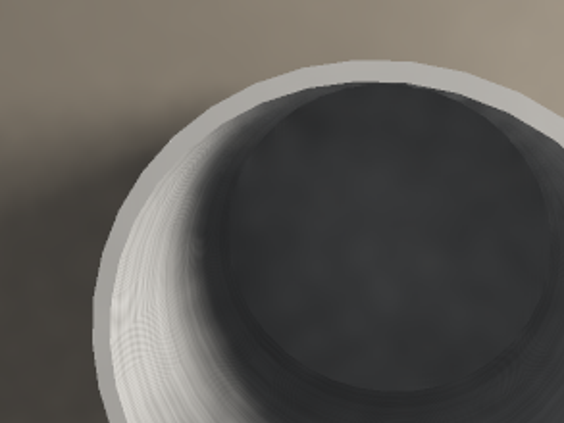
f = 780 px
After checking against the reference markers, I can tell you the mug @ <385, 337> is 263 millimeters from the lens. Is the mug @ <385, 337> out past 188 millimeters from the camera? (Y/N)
Y
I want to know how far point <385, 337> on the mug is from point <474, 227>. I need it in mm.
45
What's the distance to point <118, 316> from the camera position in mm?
159
